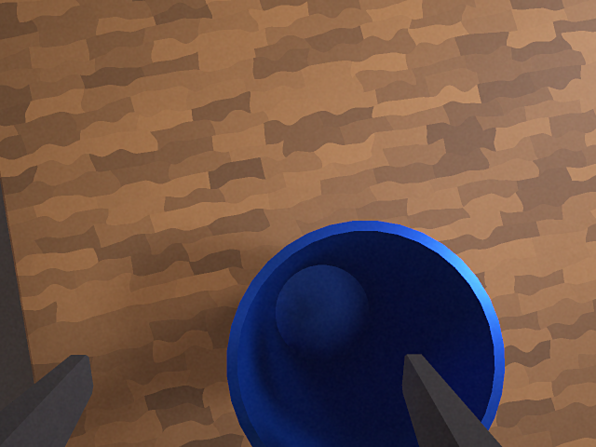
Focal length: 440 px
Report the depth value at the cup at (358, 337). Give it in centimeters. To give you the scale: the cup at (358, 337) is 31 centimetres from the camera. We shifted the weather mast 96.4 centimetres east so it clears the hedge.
31 centimetres.
